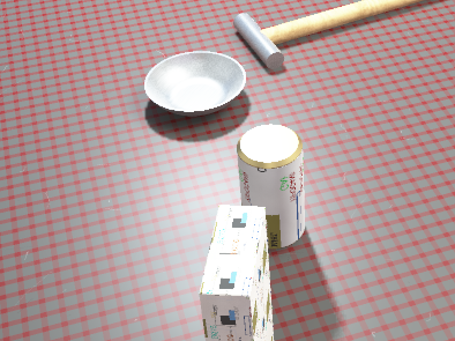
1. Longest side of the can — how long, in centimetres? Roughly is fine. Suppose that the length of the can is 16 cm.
16
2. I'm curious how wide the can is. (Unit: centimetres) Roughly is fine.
8
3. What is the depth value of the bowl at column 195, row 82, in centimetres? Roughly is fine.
143
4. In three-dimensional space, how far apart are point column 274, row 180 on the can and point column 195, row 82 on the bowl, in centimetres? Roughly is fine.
41
